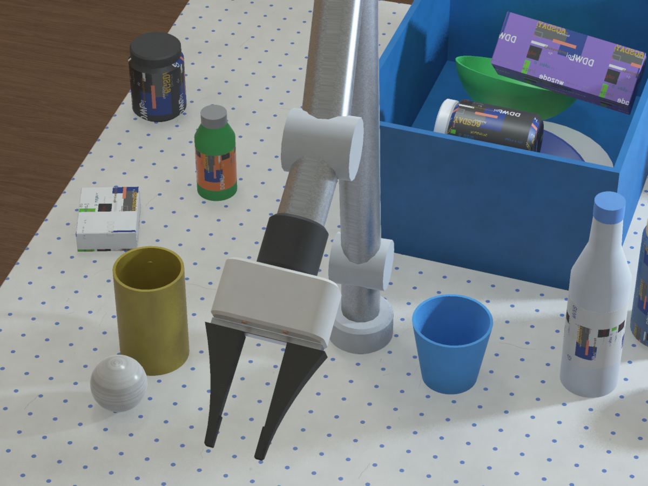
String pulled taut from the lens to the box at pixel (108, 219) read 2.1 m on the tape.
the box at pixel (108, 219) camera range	2.1 m.
